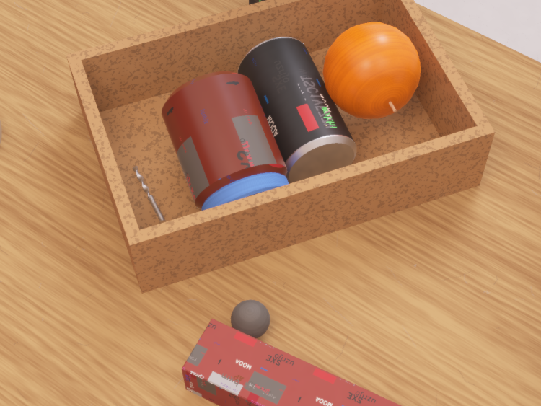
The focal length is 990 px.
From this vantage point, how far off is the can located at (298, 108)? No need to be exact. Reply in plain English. The range from the camera to the can located at (298, 108) is 81 cm.
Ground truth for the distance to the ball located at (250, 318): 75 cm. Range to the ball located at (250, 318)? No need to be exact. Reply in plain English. In camera coordinates, the ball located at (250, 318) has a depth of 75 cm.
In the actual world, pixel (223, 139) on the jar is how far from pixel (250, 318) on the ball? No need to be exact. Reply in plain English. As the crow flies, pixel (223, 139) on the jar to pixel (250, 318) on the ball is 14 cm.
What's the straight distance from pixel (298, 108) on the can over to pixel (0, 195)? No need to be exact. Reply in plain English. Going straight from pixel (298, 108) on the can to pixel (0, 195) covers 27 cm.
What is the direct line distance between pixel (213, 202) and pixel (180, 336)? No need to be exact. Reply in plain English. Pixel (213, 202) and pixel (180, 336) are 11 cm apart.
